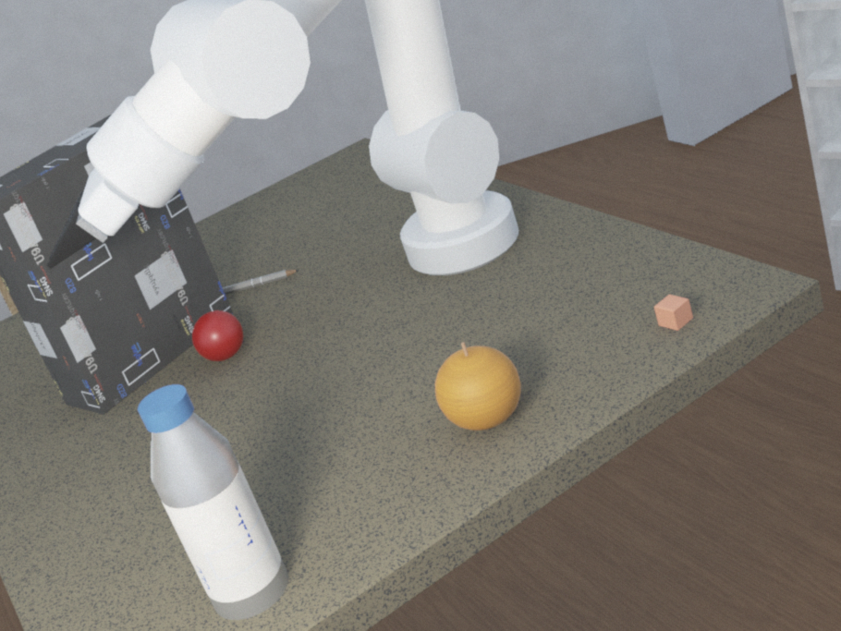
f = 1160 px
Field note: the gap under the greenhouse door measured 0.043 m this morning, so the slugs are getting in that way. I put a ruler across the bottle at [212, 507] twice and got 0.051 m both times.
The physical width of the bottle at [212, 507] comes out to 0.051 m.
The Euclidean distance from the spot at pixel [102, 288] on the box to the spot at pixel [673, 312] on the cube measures 0.51 m.
